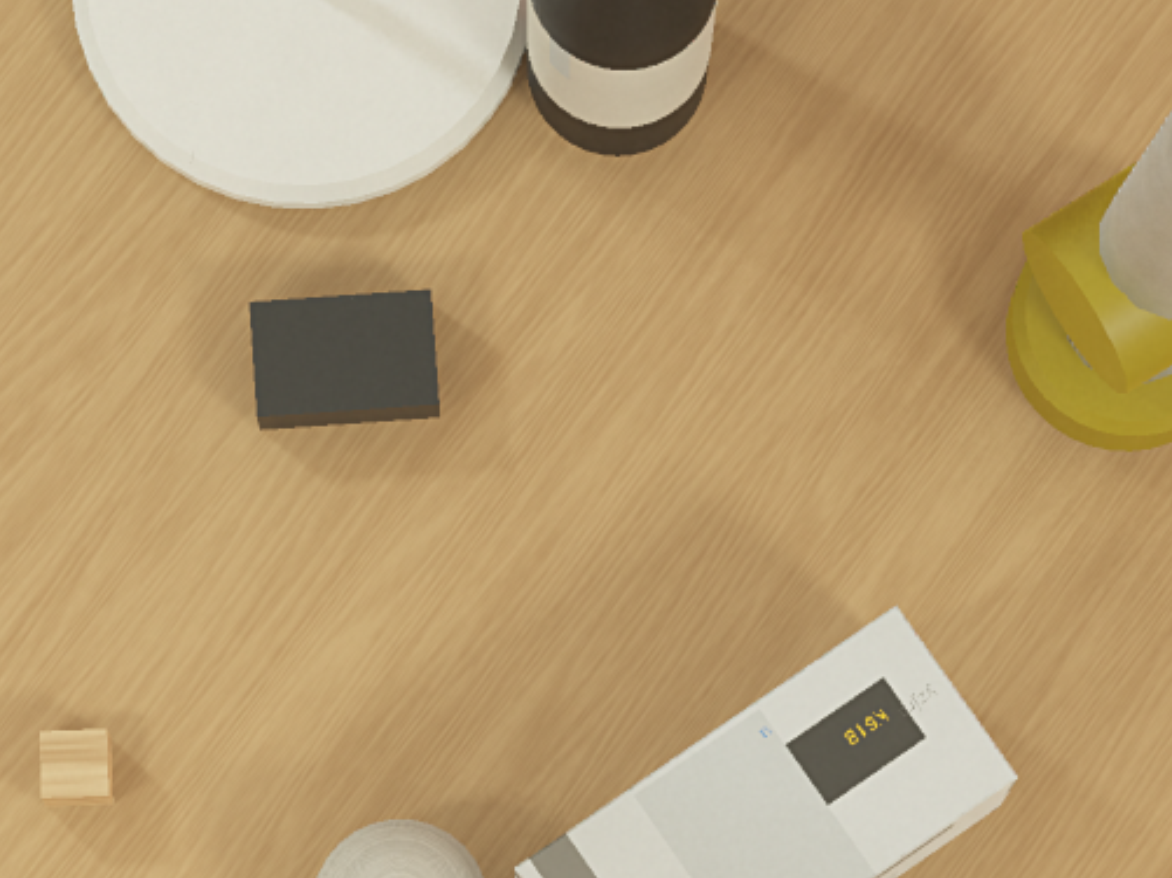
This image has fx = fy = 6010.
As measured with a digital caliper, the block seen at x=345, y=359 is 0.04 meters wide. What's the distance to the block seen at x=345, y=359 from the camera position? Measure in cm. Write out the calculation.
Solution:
True size ≈ 4.0 cm (given)
Opposite edges: (340, 295), (348, 421)
Size in the image = √((348 - 340)² + (421 - 295)²) = 126 px
Depth = focal length × true size / size in the image = 6010 × 4.0 / 126 = 190.8 cm
